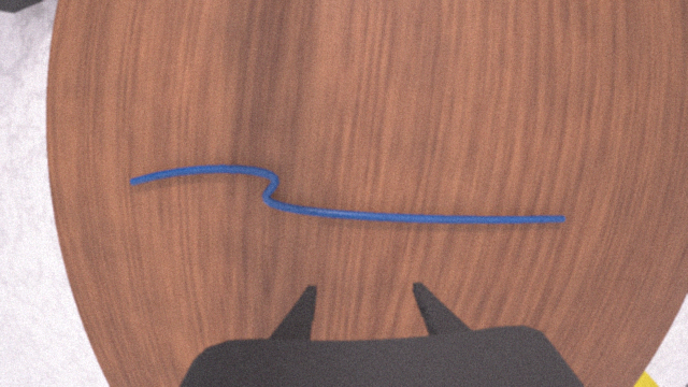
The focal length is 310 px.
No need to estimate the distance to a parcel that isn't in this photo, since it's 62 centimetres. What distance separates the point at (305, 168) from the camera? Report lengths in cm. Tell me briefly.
22.6 centimetres, roughly.
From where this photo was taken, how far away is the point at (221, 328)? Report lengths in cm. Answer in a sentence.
That's 26.6 centimetres.
